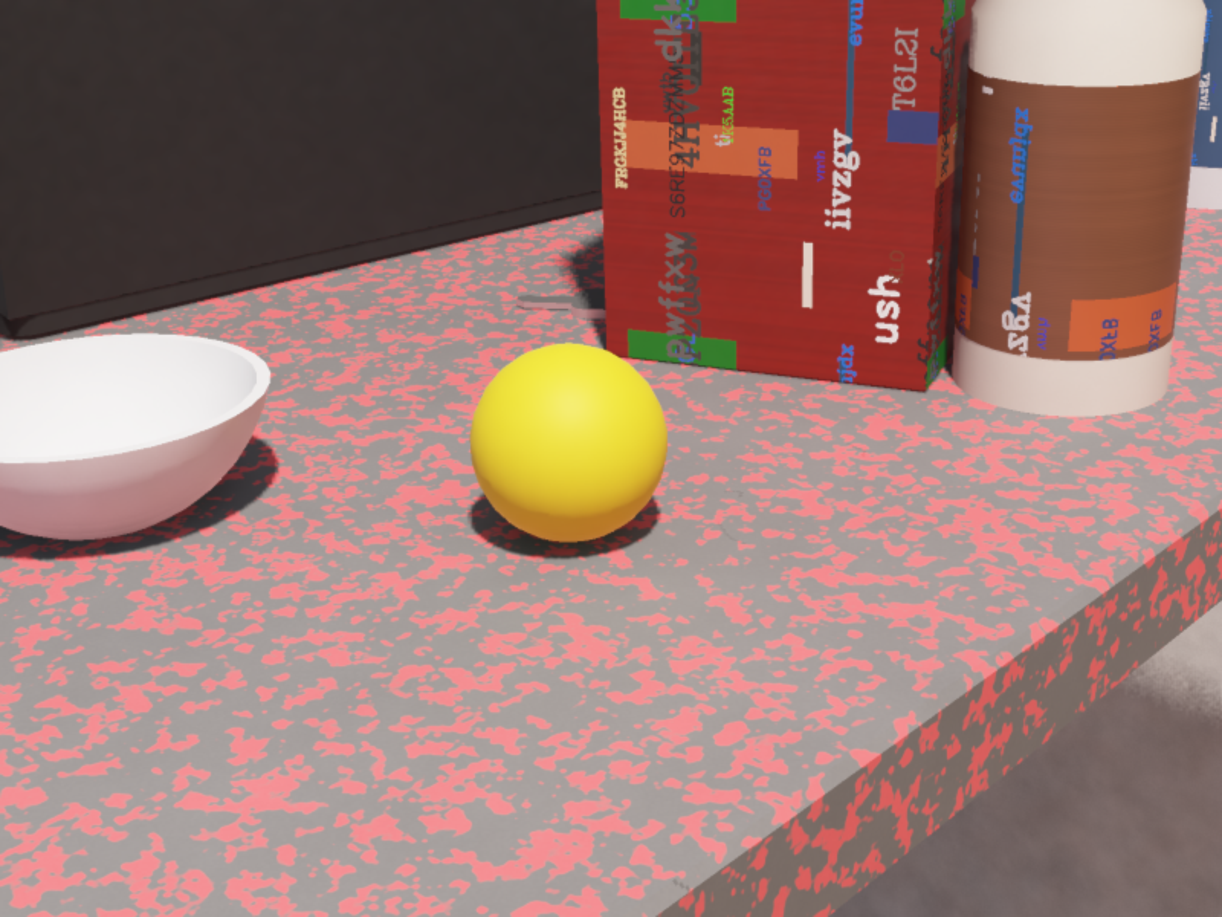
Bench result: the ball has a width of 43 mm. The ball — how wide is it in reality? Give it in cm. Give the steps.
True size = 4.3 cm, as given
There's nothing to calculate: the width is 4.3 cm.
